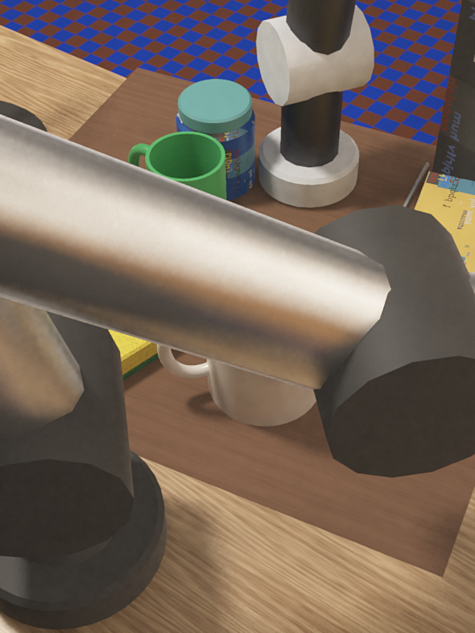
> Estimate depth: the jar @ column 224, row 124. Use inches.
The camera is 32.7 inches from the jar @ column 224, row 124.
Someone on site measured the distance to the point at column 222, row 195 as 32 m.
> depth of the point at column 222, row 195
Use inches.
I think there's been a mix-up: it looks like 31.7 inches, not 32 m.
